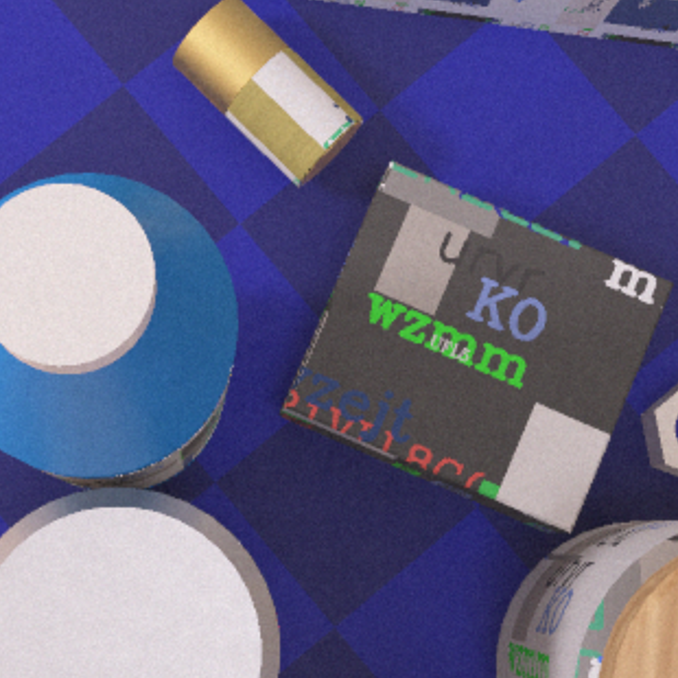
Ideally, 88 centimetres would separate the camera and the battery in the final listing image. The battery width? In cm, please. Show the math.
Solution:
Depth ≈ 42.0 cm
Edges: (233, 121), (298, 56)
Span in pixels = √((298 − 233)² + (121 − 56)²) = 92 px
Focal length ≈ 1530 px
Real span = depth × span in pixels / focal length = 42.0 × 92 / 1530 = 2.5 cm
